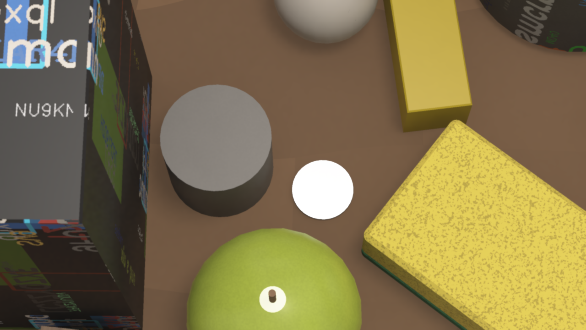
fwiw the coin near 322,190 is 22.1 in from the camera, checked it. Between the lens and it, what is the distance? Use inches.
22.1 in

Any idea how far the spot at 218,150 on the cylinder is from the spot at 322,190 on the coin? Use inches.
2 in

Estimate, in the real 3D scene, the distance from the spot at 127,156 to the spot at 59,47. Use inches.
3.6 in

